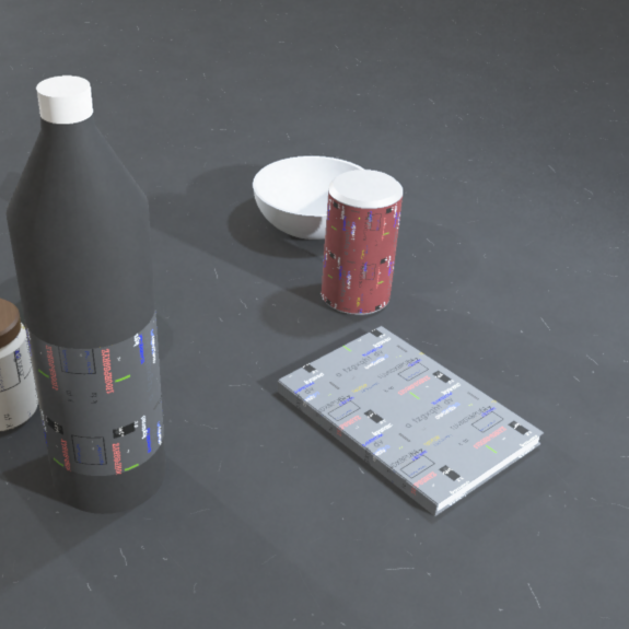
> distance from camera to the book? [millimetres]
761 millimeters.
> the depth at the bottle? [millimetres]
582 millimeters.
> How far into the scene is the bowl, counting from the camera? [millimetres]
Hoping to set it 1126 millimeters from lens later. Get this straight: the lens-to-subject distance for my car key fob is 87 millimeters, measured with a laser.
1048 millimeters.
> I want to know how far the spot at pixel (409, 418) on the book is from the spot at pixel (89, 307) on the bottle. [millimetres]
303 millimeters.
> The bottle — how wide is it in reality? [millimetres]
84 millimeters.
